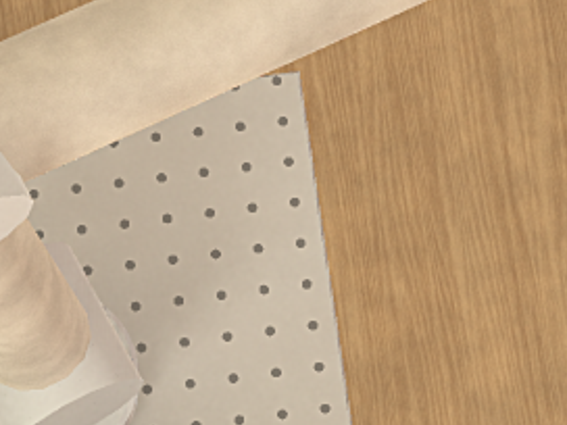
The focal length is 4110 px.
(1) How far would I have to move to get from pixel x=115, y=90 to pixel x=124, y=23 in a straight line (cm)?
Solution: Approximately 4cm.
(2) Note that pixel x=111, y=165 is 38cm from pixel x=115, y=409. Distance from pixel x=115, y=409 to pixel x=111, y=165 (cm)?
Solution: 38cm.
